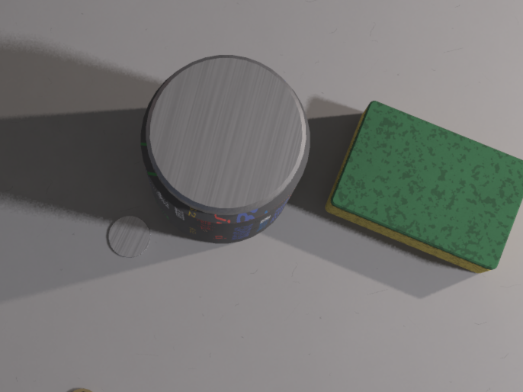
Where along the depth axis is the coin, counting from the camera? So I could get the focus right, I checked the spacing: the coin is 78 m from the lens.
78 m can't be right. It looks like about 78.3 cm.

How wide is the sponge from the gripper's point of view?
6.9 cm.

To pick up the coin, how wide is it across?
2.4 cm.

